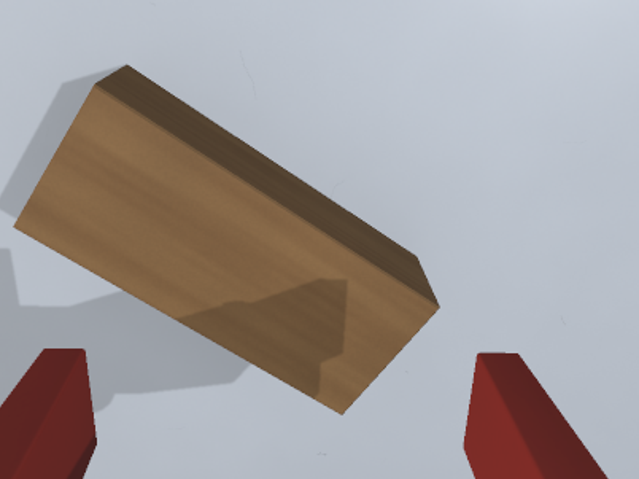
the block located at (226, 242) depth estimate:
14.9 centimeters
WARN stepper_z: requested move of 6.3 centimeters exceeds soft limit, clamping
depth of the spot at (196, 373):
20.2 centimeters
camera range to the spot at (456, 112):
17 centimeters
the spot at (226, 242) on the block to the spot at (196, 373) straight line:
7.2 centimeters
